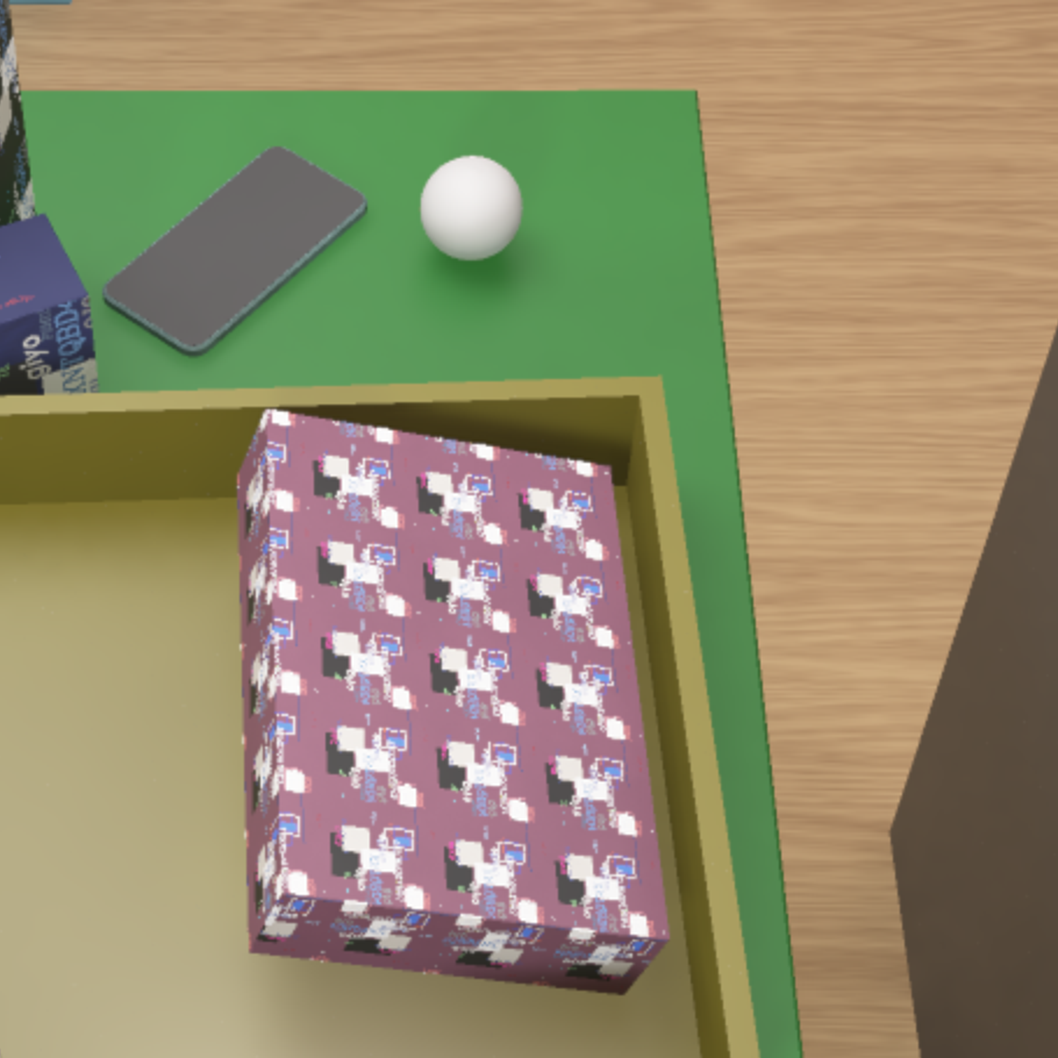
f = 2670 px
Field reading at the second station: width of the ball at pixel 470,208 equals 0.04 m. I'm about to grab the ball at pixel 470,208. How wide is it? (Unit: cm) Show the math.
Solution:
True size ≈ 4.0 cm (from the question)
There's nothing to calculate: the width is 4.0 cm.
